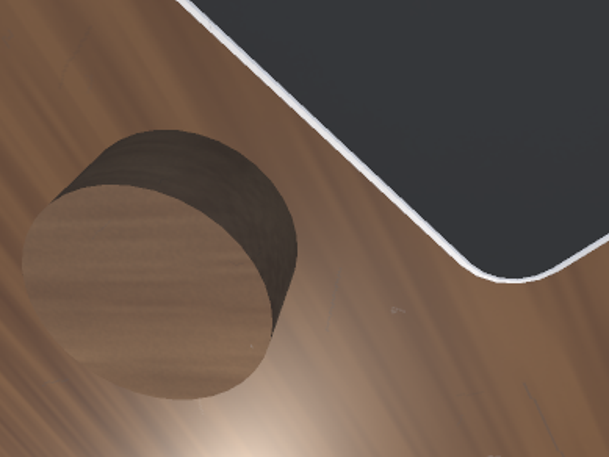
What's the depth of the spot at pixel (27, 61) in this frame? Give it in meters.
About 0.107 m.
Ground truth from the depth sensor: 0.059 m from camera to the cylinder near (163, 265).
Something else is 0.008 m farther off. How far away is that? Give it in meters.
0.067 m.
